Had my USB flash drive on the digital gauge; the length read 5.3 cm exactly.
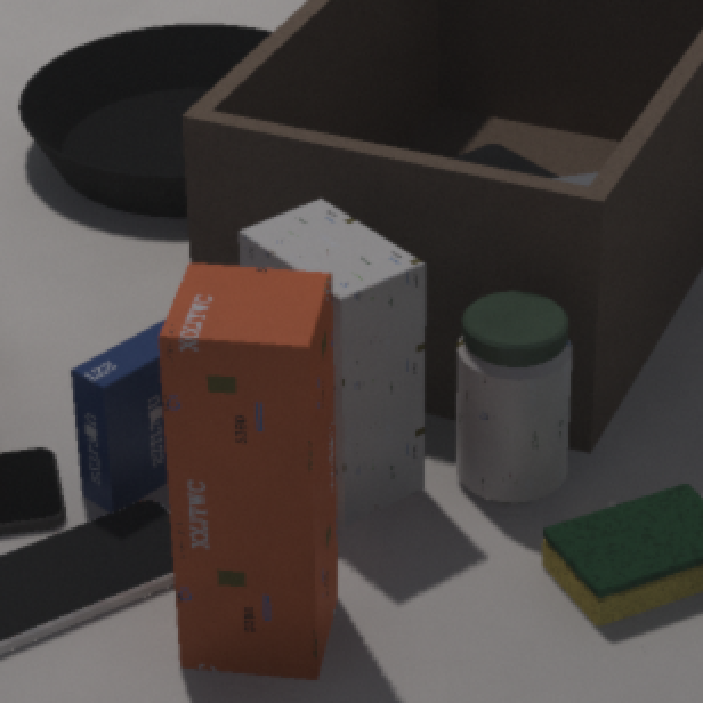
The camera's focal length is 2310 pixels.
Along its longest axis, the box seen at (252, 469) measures 21.5 cm.
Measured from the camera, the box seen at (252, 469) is 112 cm away.
